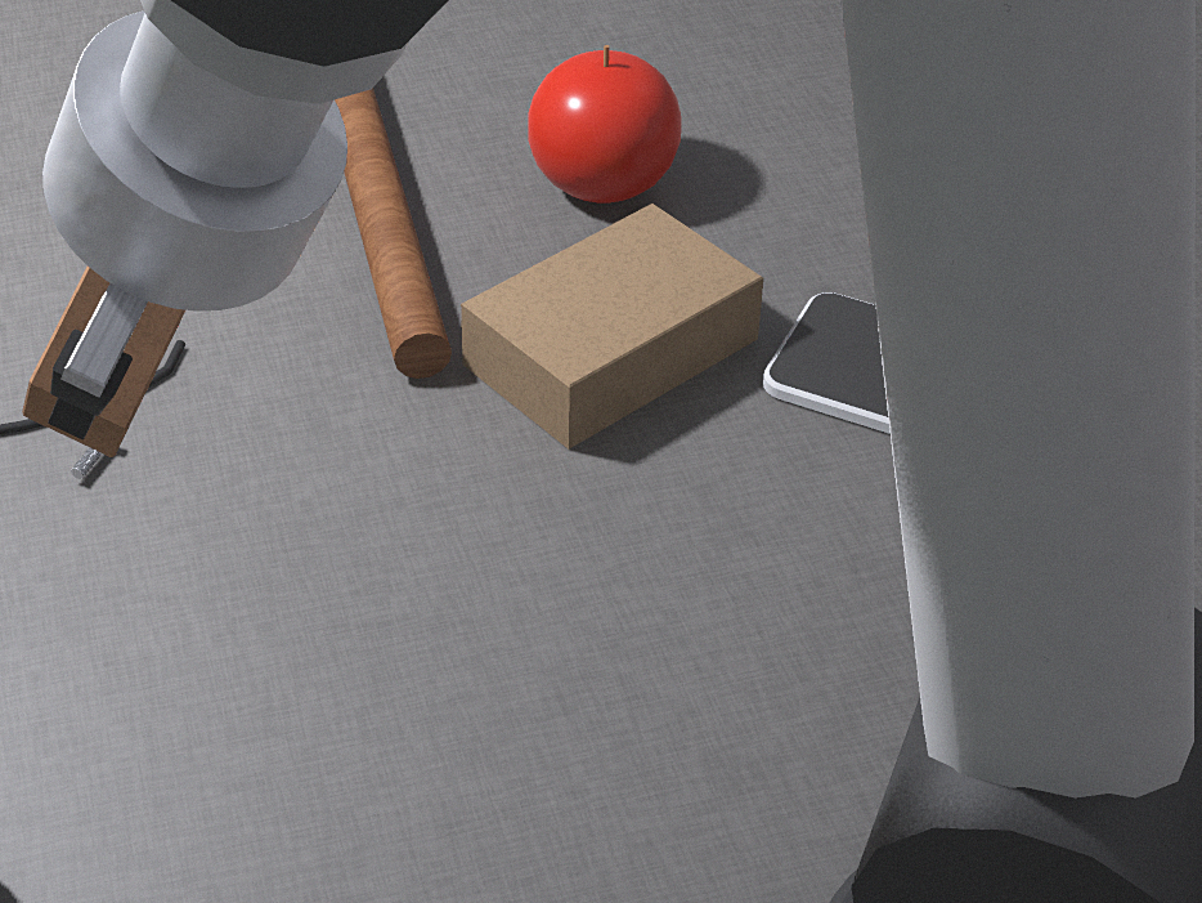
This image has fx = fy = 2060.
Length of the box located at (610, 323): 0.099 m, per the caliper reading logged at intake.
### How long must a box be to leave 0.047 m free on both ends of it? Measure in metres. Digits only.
0.193

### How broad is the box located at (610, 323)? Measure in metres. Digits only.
0.066

